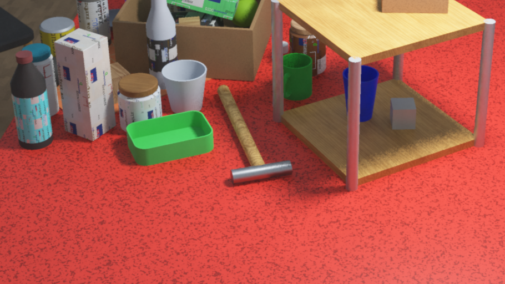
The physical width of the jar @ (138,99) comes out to 0.08 meters.
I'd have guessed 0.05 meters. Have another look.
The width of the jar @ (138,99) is 0.08 meters.
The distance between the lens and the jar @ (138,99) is 2.07 meters.
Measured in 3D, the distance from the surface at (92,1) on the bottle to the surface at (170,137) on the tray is 0.44 meters.
